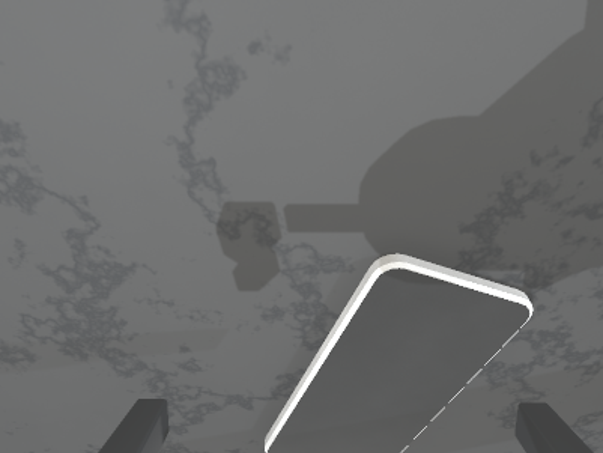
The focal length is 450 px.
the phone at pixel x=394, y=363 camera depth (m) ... 0.213
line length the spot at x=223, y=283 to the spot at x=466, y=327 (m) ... 0.108
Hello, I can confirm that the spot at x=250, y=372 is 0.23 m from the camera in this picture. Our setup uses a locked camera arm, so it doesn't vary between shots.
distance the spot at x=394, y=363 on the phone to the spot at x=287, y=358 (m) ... 0.052
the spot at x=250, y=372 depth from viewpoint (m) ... 0.23
